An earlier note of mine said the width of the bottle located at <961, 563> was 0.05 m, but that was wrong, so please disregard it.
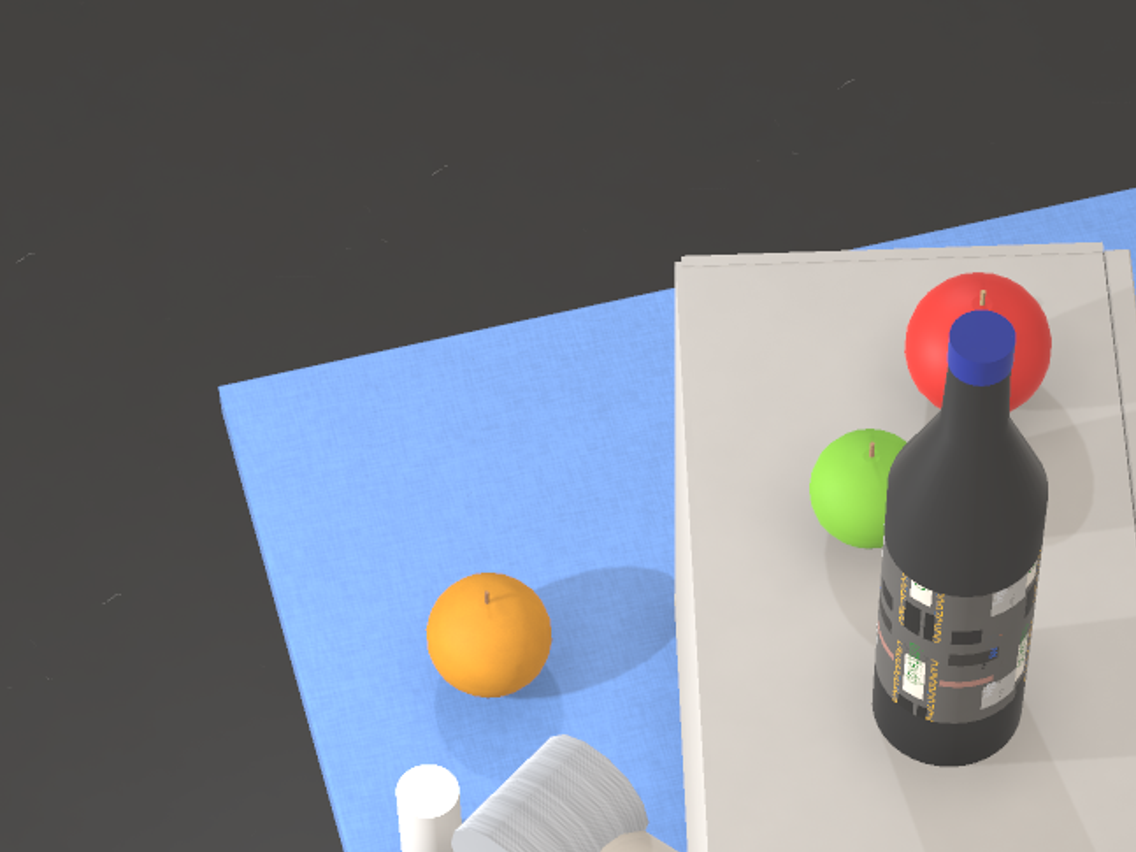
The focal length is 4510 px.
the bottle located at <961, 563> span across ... 0.07 m.
